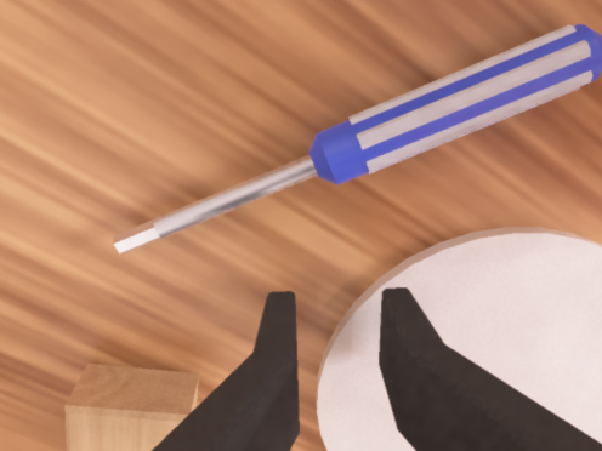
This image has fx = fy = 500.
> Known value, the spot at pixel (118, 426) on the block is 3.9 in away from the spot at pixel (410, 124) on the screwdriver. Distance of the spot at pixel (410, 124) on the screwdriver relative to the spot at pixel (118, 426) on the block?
3.9 in
